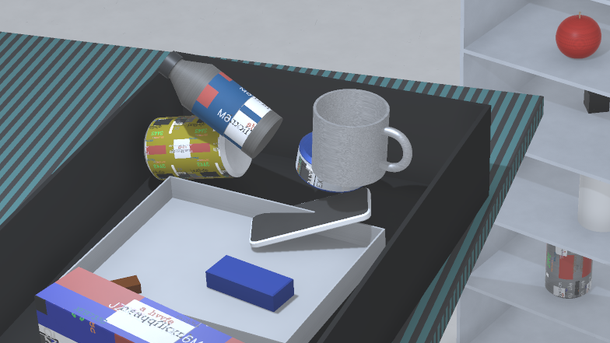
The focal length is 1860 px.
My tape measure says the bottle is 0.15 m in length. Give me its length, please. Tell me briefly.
0.15 m end to end.

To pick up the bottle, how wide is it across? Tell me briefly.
0.06 m wide.

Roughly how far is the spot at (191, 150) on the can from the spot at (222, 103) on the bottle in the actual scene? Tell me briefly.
It comes to 0.09 m.

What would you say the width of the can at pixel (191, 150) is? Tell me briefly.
0.07 m

